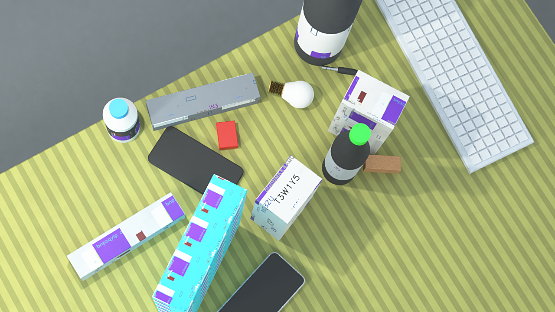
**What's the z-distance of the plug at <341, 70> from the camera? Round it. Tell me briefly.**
The plug at <341, 70> sits 1.7m from the camera.

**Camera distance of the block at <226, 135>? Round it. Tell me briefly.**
Along the camera's viewing axis, the block at <226, 135> is 1.6m out.

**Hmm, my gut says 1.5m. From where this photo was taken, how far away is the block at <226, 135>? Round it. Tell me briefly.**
Along the camera's viewing axis, the block at <226, 135> is 1.6m out.

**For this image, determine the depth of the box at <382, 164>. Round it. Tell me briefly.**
The camera is separated from the box at <382, 164> by 1.6m.

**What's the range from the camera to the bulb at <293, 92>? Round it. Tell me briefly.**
Seen from the camera, the bulb at <293, 92> lies at a depth of 1.6m.

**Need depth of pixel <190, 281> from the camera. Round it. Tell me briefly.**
Pixel <190, 281> is at a depth of 1.3m.

